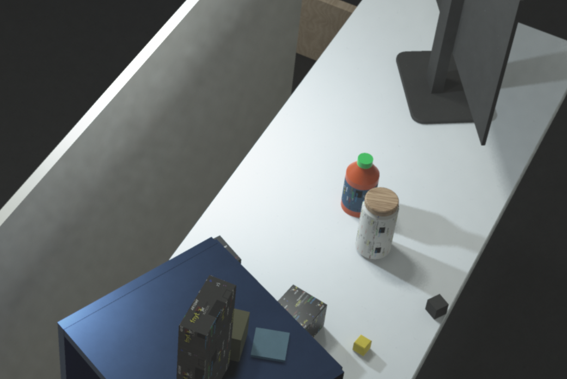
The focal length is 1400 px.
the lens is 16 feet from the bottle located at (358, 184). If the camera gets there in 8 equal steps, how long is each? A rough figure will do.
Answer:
2 feet
